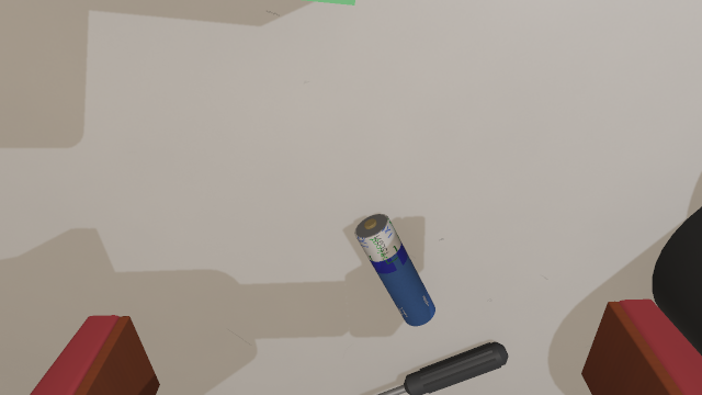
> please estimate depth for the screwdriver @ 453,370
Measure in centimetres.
Approximately 20.2 centimetres.
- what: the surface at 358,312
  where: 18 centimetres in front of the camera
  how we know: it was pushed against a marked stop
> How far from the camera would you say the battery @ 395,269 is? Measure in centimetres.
The camera is 15.2 centimetres from the battery @ 395,269.
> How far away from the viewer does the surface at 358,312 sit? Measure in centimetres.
The answer is 18 centimetres.
